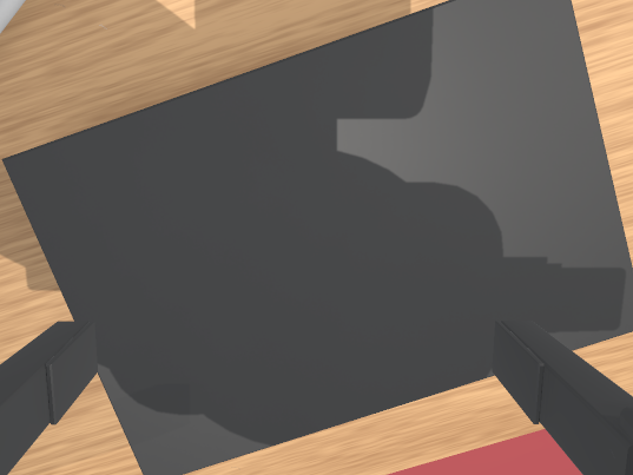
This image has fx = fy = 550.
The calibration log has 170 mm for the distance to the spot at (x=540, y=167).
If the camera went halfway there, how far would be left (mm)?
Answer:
Going by the figure you gave, it's 85 mm.
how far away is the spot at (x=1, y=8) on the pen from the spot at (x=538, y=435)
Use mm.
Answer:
Straight line: 276 mm.
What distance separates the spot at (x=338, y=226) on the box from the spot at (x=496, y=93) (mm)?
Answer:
Straight line: 62 mm.
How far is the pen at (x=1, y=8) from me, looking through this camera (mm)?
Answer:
190 mm from the camera.
